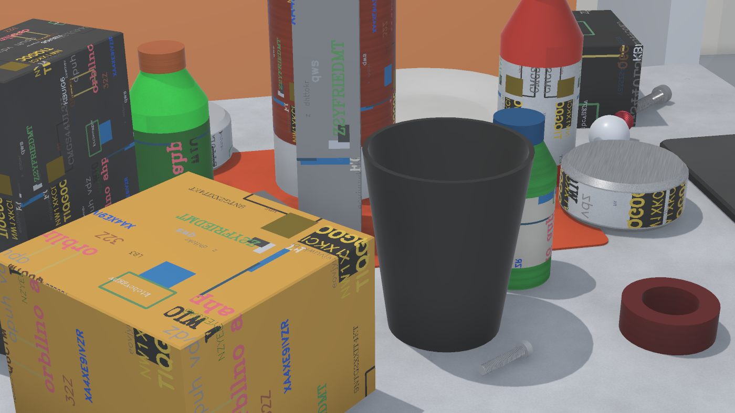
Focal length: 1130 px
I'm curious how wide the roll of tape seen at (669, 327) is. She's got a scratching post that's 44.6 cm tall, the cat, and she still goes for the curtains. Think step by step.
Distance from the camera ≈ 62.6 cm
Opposite edges: (620, 309), (717, 323)
Span in pixels = √((717 − 620)² + (323 − 309)²) = 98 px
Real span = distance from the camera × span in pixels ÷ focal length = 62.6 × 98 ÷ 1130 = 5.4 cm
